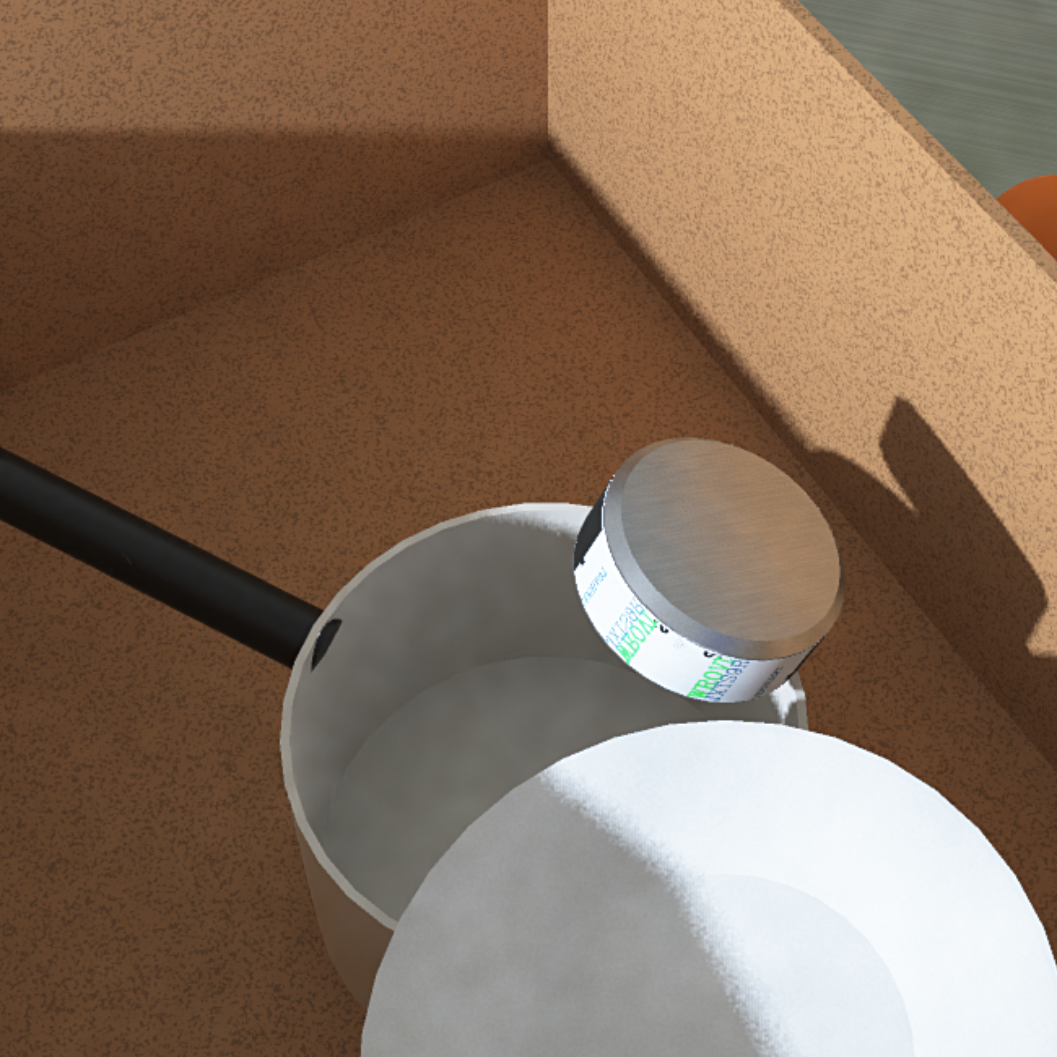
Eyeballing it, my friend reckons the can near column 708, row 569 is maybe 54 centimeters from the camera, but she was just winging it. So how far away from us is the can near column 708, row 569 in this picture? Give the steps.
True span ≈ 8.2 cm
Endpoints: (604, 493), (813, 650)
Span in the image = √((813 - 604)² + (650 - 493)²) = 261 px
Focal length ≈ 2240 px
Depth = focal length × true span / span in the image = 2240 × 8.2 / 261 = 70.4 cm
